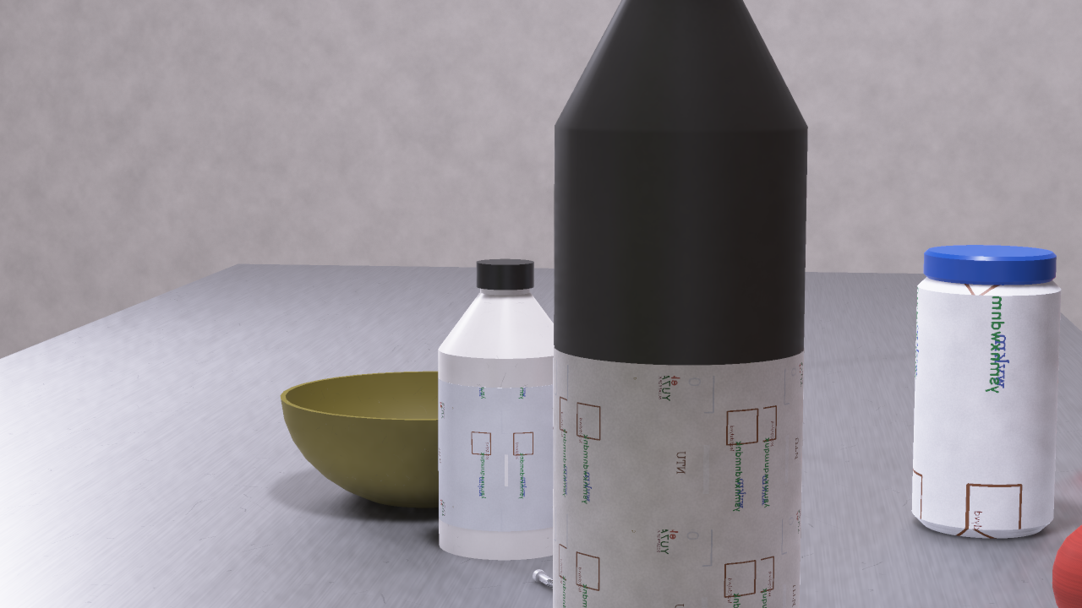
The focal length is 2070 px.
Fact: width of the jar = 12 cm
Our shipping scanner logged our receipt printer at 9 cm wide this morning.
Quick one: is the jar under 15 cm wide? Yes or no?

yes

